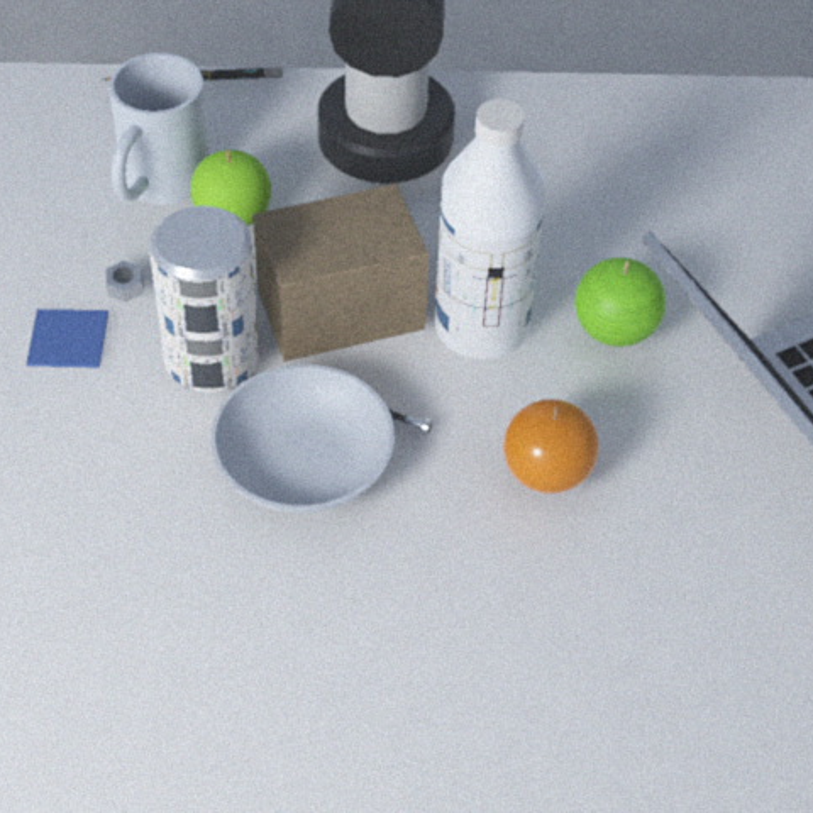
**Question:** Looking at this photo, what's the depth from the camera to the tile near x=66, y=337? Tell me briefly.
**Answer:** Depth: 1.2 m.

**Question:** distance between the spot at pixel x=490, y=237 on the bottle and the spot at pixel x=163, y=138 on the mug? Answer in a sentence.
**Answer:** The distance is about 0.28 m.

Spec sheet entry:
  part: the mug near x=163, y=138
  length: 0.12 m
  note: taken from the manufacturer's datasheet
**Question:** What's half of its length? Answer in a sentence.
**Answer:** That comes to 0.06 m.

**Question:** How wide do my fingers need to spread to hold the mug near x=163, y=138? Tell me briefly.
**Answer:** 0.07 m

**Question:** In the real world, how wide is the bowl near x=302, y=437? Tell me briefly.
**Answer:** 0.13 m

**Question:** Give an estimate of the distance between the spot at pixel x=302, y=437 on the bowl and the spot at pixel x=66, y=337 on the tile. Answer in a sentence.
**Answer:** It comes to 0.2 m.

